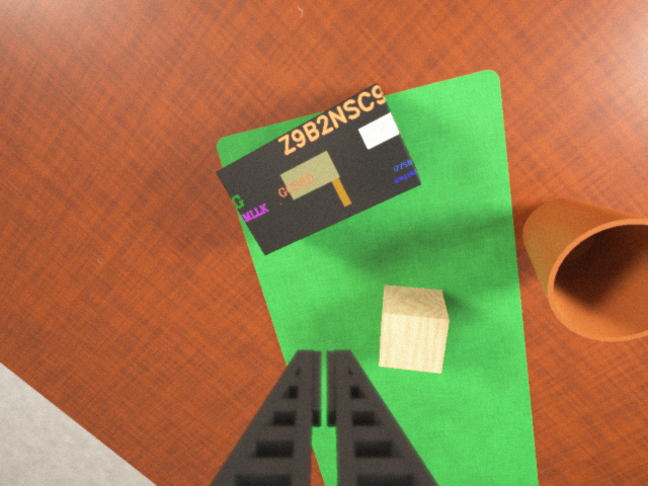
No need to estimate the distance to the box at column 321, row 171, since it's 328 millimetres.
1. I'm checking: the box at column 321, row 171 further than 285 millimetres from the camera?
Yes.
